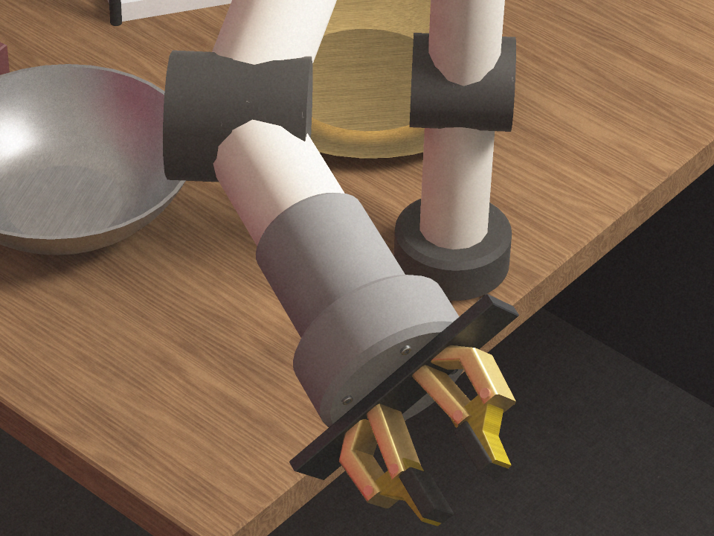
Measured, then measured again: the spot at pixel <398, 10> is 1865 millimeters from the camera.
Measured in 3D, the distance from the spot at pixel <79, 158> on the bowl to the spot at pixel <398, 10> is 286 millimeters.
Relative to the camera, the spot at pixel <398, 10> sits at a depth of 1865 millimeters.
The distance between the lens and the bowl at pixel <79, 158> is 1738 millimeters.
